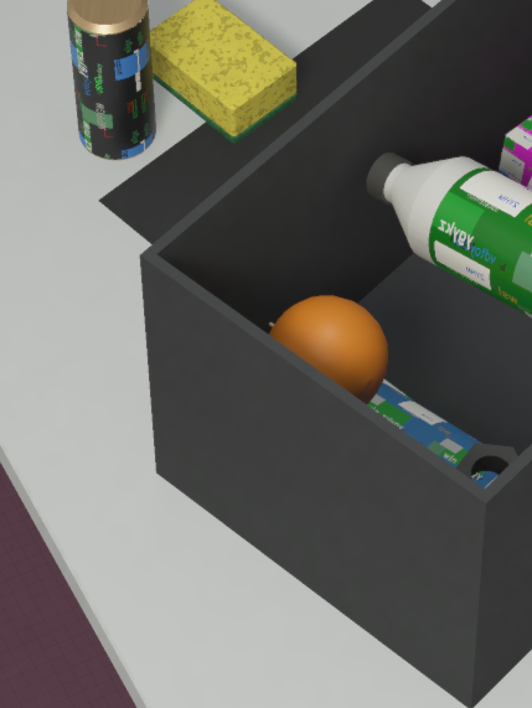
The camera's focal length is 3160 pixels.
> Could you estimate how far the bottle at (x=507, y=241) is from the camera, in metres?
1.87 m.
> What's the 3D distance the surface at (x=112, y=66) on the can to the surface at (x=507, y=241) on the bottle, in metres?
0.34 m.
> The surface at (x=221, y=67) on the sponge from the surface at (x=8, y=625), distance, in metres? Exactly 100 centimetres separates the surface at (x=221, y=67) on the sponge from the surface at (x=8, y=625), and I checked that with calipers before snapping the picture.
1 m.
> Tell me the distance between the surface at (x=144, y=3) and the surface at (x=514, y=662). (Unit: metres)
0.5 m.
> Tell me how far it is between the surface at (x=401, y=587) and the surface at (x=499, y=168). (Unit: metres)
0.33 m.
